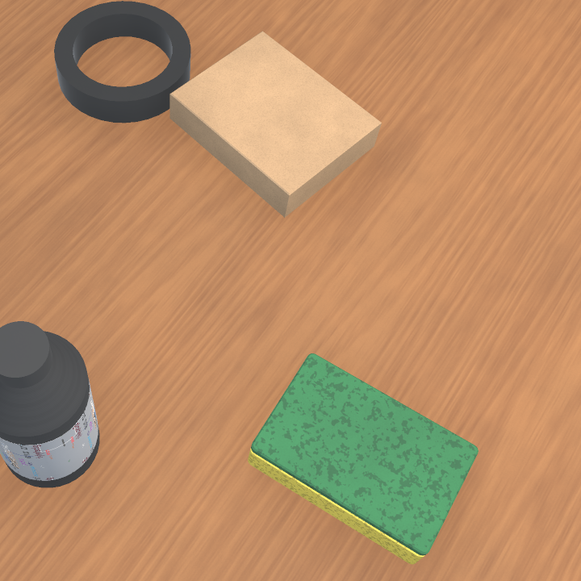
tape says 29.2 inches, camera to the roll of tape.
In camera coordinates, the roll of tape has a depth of 29.2 inches.
